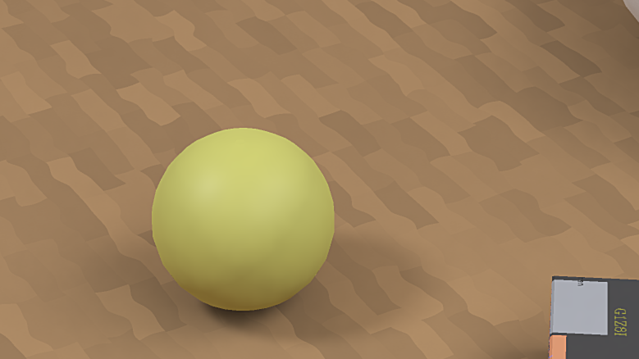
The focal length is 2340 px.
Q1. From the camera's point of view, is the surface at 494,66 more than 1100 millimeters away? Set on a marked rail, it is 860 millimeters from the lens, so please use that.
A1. No

